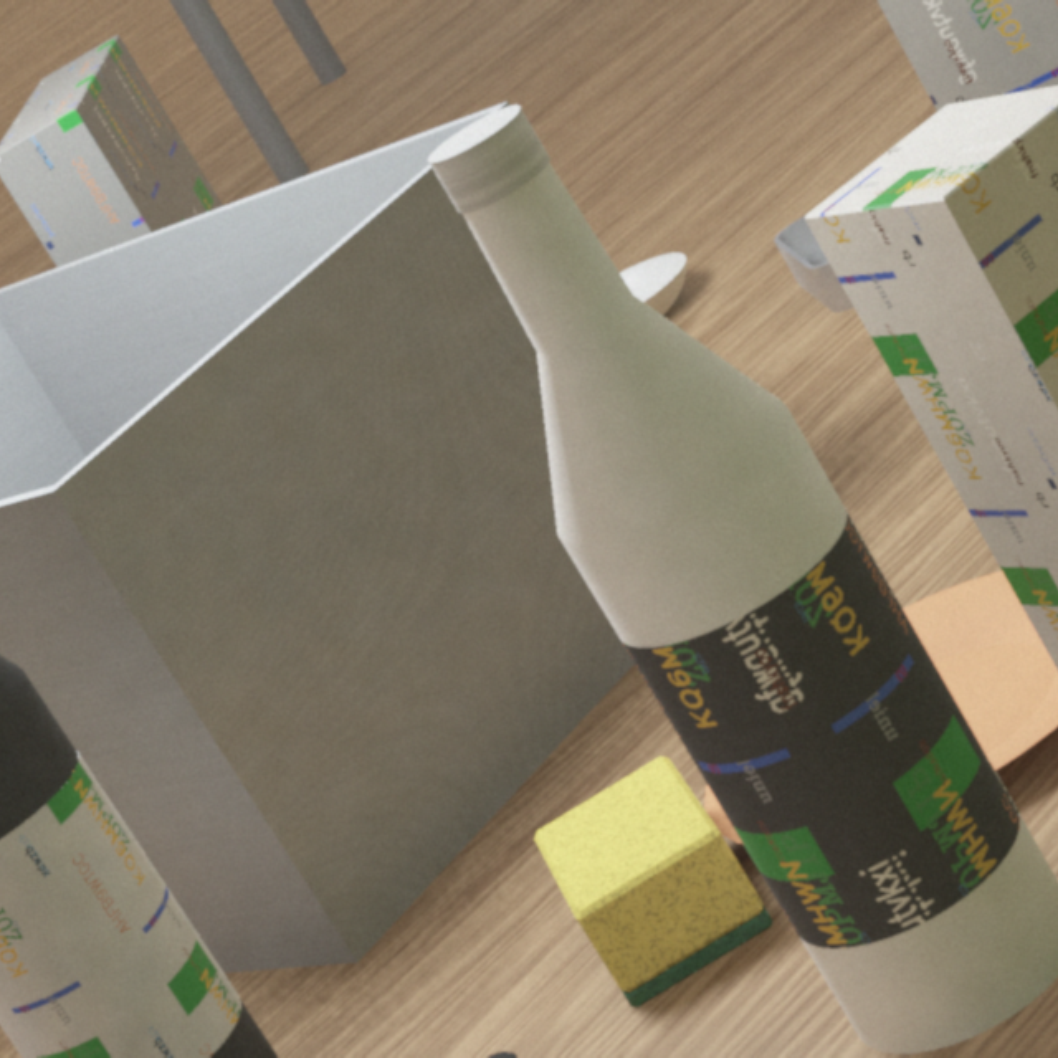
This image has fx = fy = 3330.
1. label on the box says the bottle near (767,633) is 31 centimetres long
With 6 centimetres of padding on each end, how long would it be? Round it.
That would be 43 centimetres.
